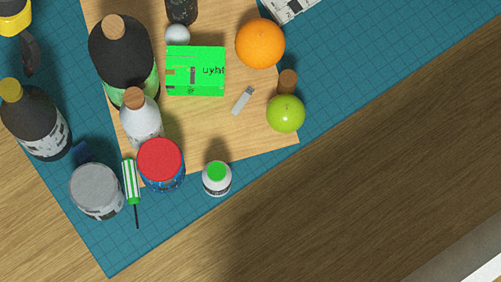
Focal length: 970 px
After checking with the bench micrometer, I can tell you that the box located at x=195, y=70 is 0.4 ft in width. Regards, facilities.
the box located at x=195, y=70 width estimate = 0.4 ft
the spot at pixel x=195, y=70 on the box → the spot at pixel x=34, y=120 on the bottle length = 1.3 ft
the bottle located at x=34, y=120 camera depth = 5.8 ft
